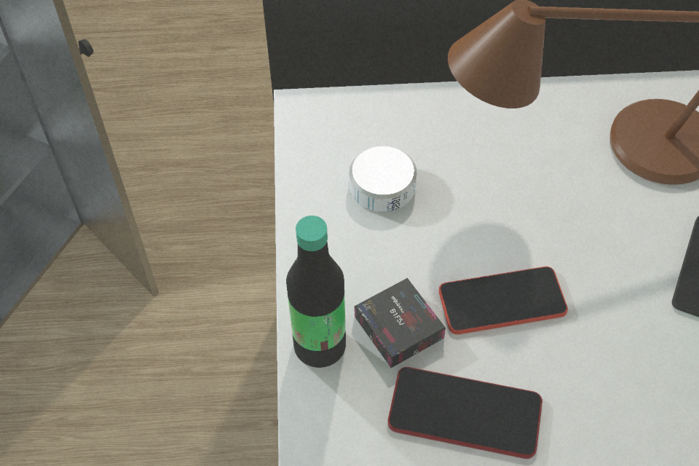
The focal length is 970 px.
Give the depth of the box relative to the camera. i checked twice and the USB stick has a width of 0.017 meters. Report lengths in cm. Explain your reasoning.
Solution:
True size: about 7.6 cm
Endpoints: (372, 341), (426, 303)
Apparent size = sqrt((426 - 372)^2 + (341 - 303)^2) = 66 px
Distance = focal length * true size / apparent size = 970 * 7.6 / 66 = 111.7 cm
